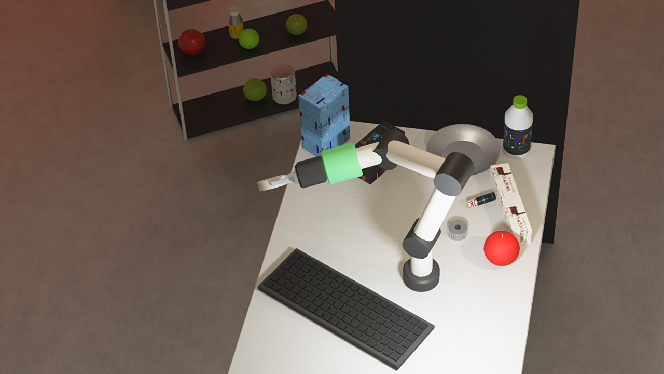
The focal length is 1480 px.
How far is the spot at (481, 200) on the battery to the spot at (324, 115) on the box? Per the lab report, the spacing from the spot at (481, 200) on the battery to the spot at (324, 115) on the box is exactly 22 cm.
I get 22 cm.
